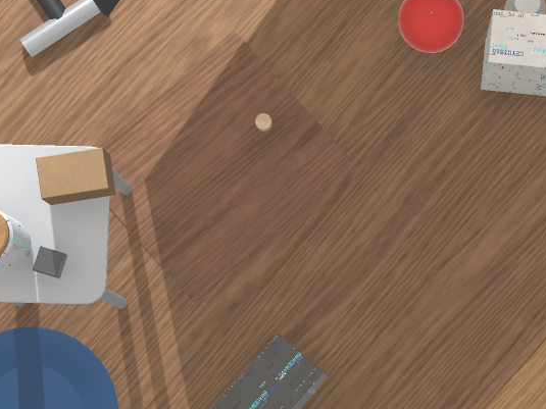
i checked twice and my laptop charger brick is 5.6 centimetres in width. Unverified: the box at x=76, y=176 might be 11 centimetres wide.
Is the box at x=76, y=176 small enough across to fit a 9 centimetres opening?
Yes
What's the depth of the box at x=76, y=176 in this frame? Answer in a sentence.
That's 243 centimetres.
